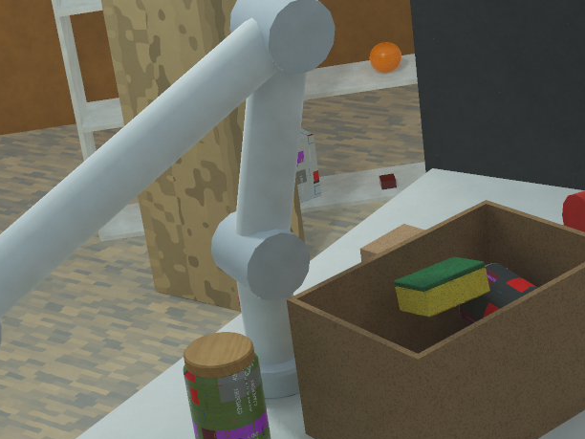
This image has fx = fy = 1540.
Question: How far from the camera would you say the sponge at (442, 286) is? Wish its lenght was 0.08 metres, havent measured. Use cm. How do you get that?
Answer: Physical size ~ 9.9 cm
Edges: (398, 304), (485, 269)
Apparent size = sqrt((485 - 398)**2 + (304 - 269)**2) = 94 px
Depth = focal length * physical size / apparent size = 1540 * 9.9 / 94 = 162.2 cm
